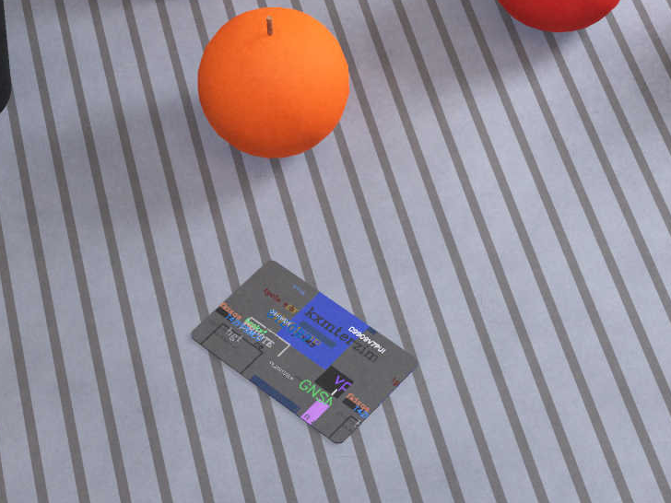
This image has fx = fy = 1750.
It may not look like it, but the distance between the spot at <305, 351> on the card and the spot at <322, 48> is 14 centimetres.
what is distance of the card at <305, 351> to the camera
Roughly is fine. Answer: 77 centimetres
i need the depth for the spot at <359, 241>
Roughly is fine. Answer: 80 centimetres
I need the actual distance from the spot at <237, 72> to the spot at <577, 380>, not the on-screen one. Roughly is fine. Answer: 20 centimetres
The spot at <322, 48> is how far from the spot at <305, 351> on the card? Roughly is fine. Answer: 14 centimetres
